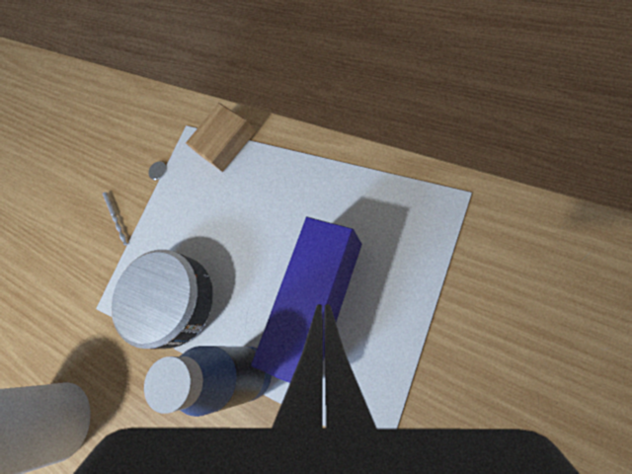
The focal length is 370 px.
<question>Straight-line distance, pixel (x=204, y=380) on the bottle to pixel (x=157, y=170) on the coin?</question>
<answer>About 25.6 centimeters.</answer>
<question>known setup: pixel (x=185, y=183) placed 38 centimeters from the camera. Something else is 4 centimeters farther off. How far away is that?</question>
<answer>42 centimeters.</answer>
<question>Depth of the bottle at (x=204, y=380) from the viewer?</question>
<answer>About 21.9 centimeters.</answer>
